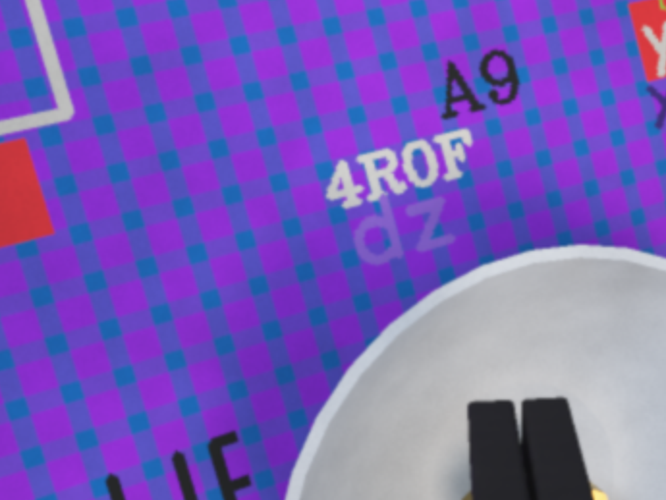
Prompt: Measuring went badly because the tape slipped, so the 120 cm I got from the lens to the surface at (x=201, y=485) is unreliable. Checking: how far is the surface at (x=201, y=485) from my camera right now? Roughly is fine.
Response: About 20 cm from the camera.

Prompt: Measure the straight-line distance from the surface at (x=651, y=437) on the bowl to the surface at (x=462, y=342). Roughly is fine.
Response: It comes to 7 cm.

